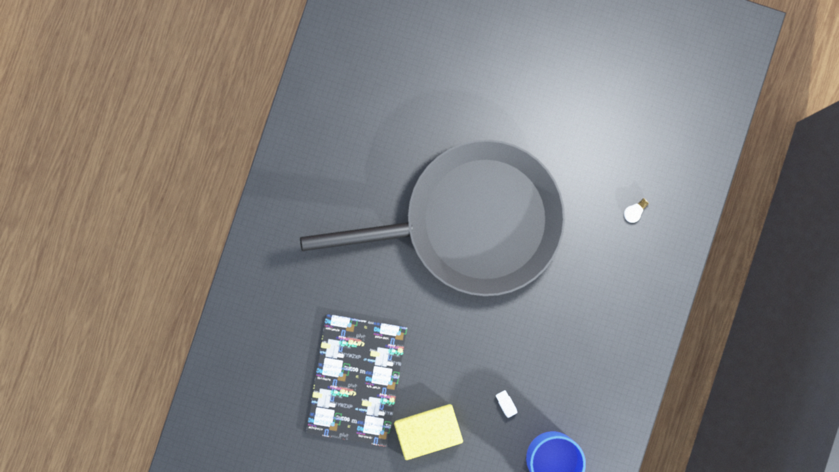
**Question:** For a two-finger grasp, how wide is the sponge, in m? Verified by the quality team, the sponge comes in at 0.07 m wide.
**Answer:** 0.07 m

